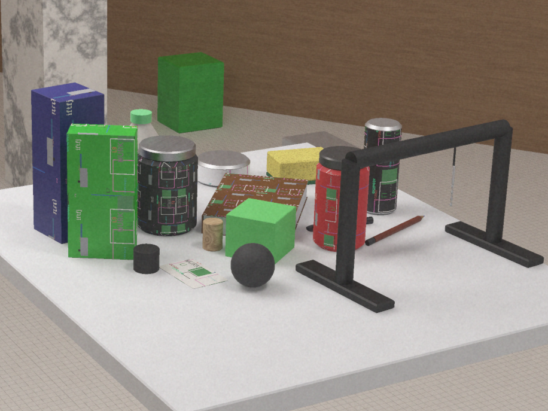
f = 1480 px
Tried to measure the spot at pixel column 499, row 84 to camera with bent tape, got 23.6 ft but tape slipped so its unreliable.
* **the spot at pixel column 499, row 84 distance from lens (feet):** 16.9
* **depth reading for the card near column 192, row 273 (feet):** 6.3
